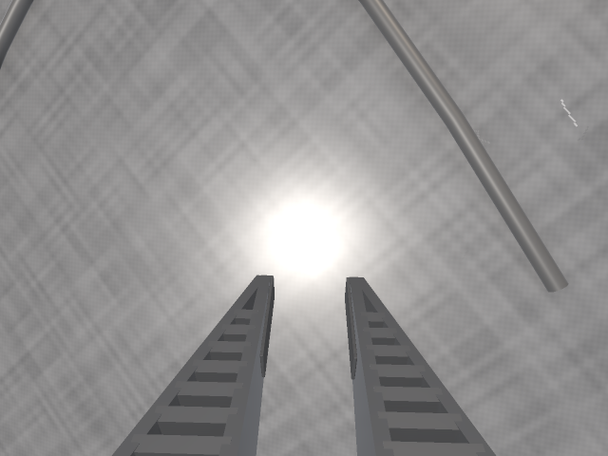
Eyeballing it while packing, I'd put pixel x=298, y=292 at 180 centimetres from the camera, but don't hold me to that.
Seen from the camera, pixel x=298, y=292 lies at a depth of 10.7 centimetres.
